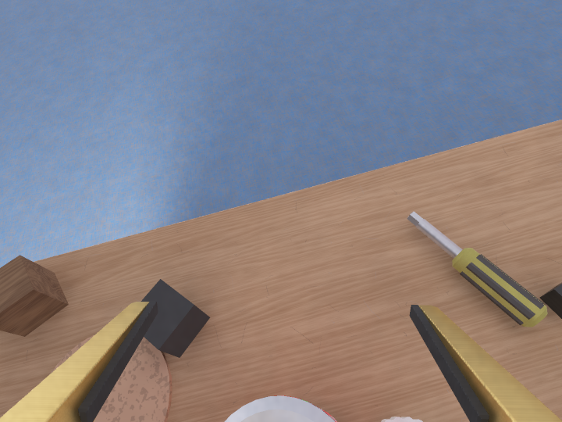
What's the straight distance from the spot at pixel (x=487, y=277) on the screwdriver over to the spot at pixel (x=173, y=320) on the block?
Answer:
about 0.22m
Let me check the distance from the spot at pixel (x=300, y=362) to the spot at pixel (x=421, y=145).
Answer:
about 1.216m
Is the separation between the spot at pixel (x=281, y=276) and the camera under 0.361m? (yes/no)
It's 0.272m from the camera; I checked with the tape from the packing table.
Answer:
yes
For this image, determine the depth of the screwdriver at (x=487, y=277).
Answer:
about 0.229m
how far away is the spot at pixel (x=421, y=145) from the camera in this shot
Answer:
about 1.272m
